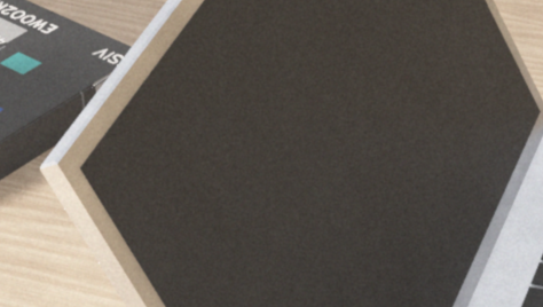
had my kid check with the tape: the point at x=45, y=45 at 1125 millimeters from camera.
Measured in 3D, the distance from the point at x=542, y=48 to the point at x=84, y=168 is 474 millimeters.
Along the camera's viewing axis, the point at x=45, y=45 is 1125 millimeters out.
